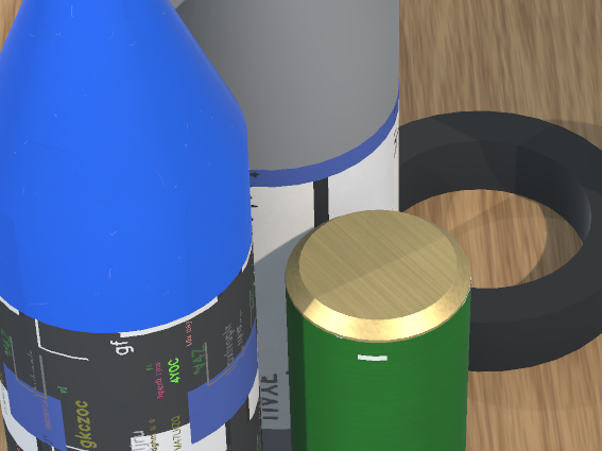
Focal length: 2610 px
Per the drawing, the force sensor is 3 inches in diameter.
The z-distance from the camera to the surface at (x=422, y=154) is 37 inches.
